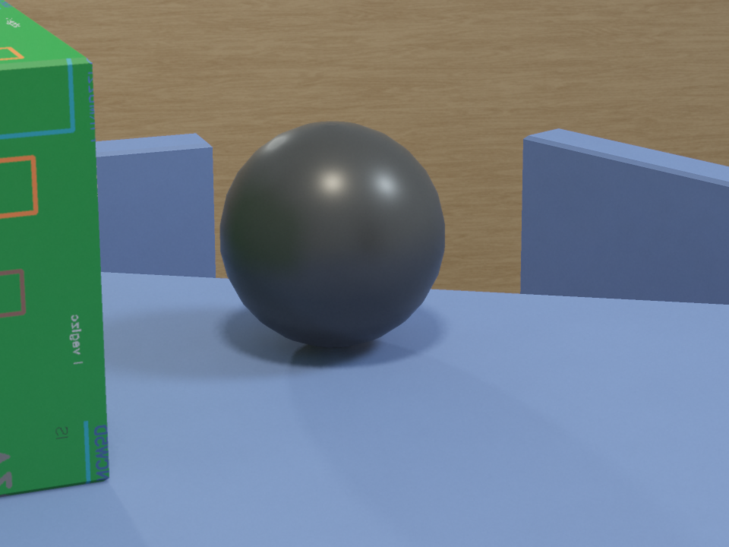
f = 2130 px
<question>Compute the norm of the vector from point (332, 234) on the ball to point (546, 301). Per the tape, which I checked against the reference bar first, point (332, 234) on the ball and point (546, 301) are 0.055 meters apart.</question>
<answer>0.055 meters</answer>
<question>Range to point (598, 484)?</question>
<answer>0.276 meters</answer>
